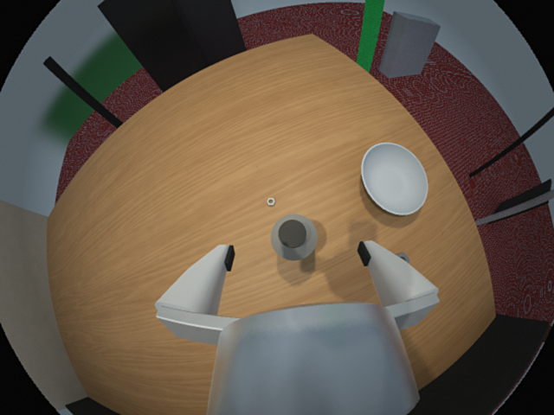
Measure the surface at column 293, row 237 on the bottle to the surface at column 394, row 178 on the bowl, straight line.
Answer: Around 0.258 meters.
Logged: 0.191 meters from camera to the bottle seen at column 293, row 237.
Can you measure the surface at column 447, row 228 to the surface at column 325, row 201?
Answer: Straight line: 0.273 meters.
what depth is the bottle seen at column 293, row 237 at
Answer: The camera is 0.191 meters from the bottle seen at column 293, row 237.
